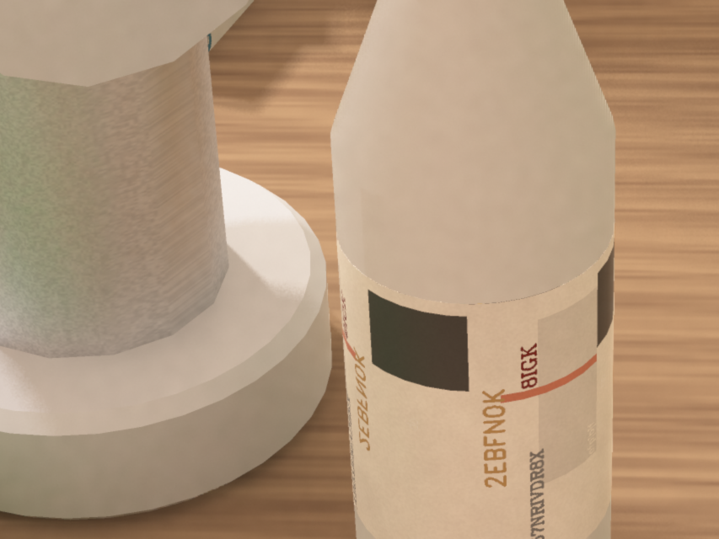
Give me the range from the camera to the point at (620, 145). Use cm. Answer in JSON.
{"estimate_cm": 78.5}
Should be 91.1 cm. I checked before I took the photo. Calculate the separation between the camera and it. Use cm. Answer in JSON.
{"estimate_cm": 91.1}
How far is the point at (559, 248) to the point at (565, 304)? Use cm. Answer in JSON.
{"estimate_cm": 1.7}
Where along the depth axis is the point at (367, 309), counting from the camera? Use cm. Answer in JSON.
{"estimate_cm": 63.2}
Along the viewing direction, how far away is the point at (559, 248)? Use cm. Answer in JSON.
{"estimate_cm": 61.2}
